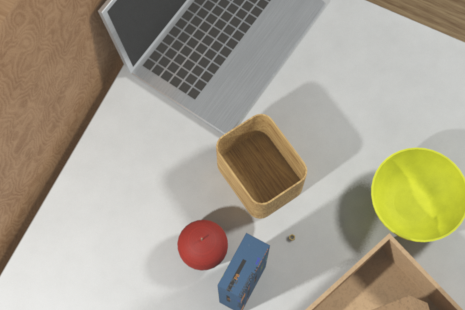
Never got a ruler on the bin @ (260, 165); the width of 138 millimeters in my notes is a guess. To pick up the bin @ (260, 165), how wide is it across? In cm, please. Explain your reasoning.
Depth ~ 127.4 cm
Opposite edges: (231, 186), (290, 144)
Apparent span = sqrt((290 - 231)**2 + (186 - 144)**2) = 72 px
Focal length ~ 800 px
Actual span = depth * apparent span / focal length = 127.4 * 72 / 800 = 11.5 cm
